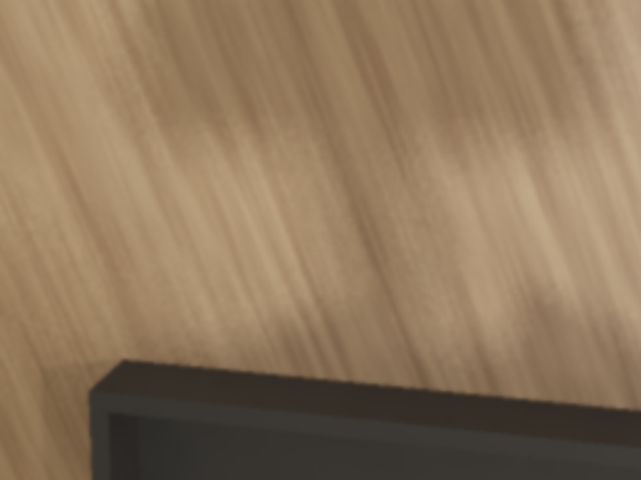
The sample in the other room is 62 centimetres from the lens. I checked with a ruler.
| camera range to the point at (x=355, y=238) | 27.4 centimetres |
